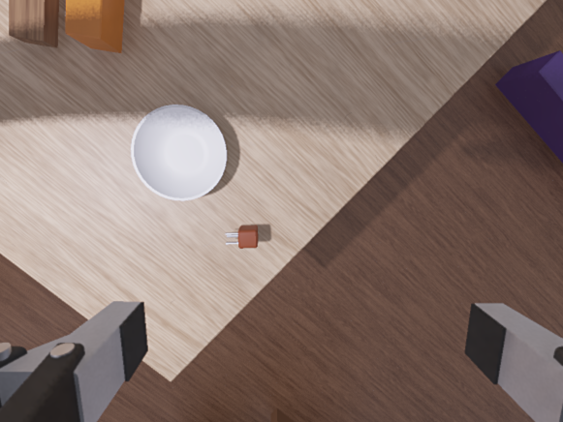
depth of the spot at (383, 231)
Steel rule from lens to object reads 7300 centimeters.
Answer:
7300 centimeters can't be right. It looks like about 137.9 centimeters.
